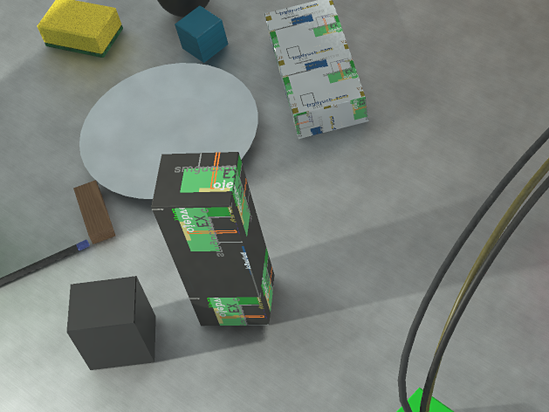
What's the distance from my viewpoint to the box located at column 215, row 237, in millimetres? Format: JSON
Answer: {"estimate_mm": 1006}
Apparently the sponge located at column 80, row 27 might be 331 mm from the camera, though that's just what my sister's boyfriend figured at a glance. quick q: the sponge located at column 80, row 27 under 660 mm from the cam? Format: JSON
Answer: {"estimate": false}
